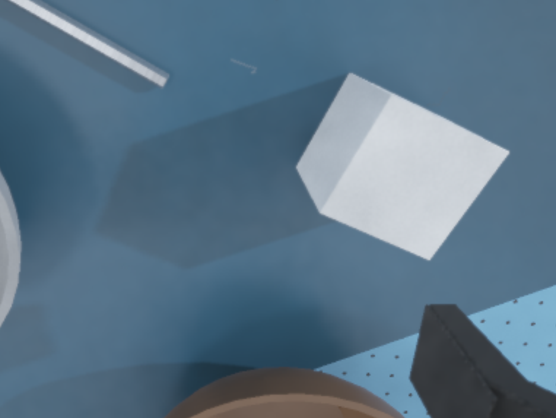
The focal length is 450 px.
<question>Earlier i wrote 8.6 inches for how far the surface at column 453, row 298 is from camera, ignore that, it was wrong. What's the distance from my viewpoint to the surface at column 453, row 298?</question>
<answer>Roughly 7.4 inches.</answer>
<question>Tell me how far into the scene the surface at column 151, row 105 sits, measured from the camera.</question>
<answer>Roughly 5.5 inches.</answer>
